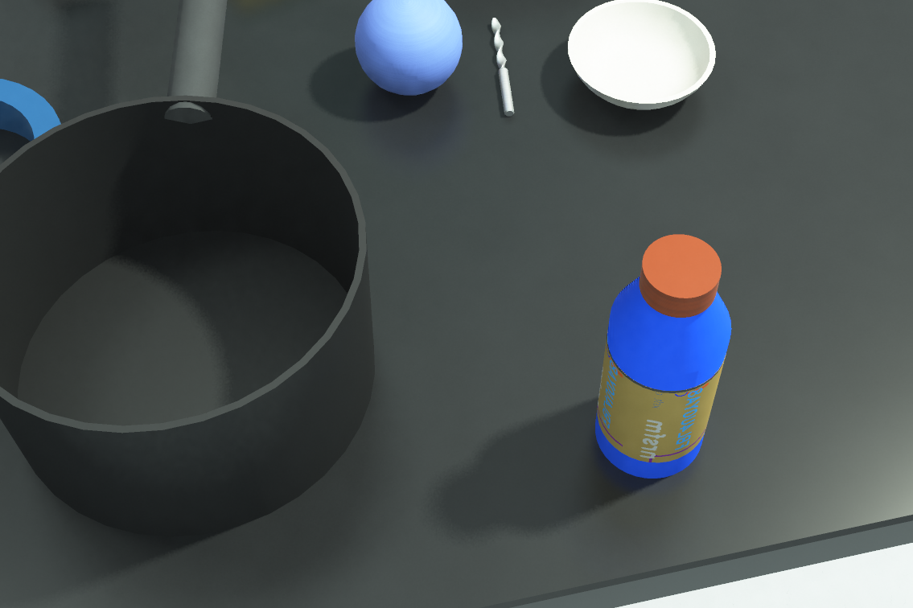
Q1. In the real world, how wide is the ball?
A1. 0.055 meters

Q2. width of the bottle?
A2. 0.047 meters

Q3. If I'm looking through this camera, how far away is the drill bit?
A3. 0.74 meters

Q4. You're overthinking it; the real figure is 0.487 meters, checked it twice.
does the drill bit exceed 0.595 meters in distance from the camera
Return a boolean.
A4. False

